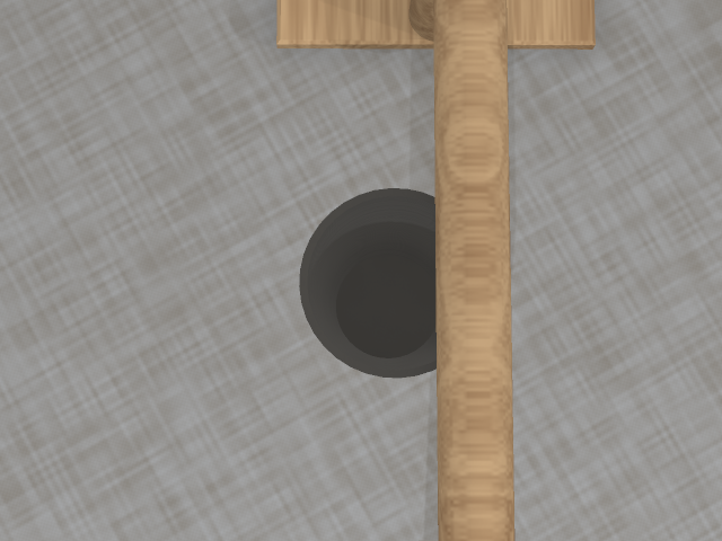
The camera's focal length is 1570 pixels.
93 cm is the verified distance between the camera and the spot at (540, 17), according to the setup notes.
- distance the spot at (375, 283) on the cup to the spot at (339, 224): 8.8 cm.
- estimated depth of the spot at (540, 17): 93 cm.
